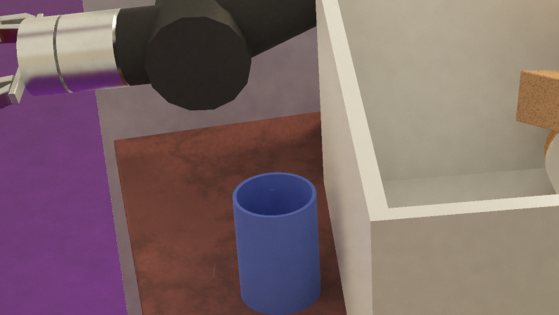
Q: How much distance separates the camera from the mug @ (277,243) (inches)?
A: 41.6 in
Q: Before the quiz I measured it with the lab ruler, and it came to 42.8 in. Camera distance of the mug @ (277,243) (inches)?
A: 42.8 in
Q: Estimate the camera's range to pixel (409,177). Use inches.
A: 50.8 in
